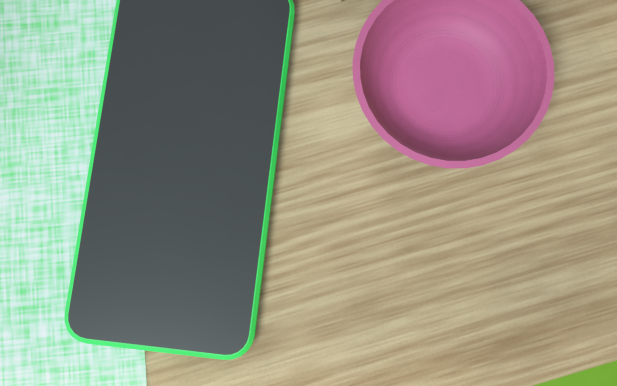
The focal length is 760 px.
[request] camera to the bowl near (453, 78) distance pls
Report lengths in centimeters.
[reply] The range from the camera to the bowl near (453, 78) is 32.3cm.
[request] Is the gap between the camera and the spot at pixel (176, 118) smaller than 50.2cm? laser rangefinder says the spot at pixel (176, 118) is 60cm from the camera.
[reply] No
